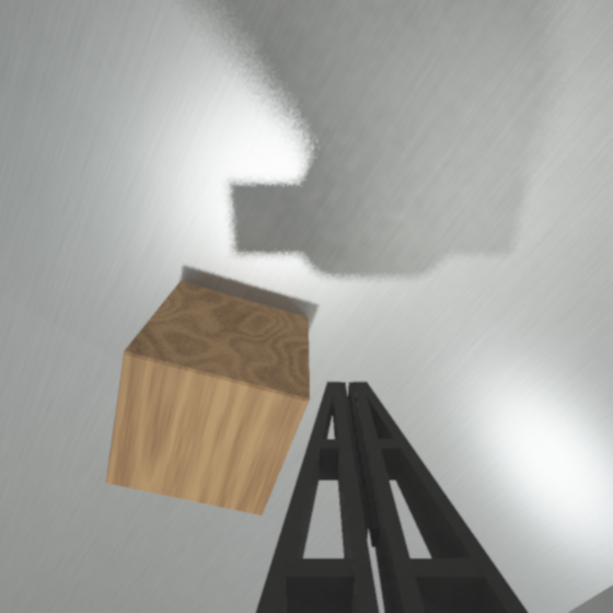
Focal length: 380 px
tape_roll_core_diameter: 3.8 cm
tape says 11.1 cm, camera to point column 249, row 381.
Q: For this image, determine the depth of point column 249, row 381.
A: 11.1 cm
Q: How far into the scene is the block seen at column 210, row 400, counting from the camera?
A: 11.2 cm
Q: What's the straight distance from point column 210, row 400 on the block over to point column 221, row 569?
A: 18.6 cm
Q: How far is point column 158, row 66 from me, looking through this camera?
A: 12.2 cm
